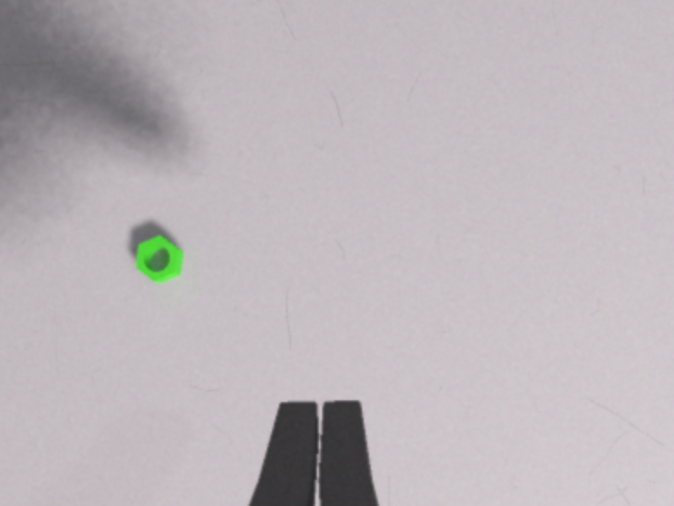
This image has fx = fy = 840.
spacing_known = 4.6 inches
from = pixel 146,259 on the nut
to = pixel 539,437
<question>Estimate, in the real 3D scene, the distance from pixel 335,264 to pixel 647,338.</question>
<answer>3.4 inches</answer>
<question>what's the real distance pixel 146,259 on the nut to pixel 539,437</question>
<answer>4.6 inches</answer>
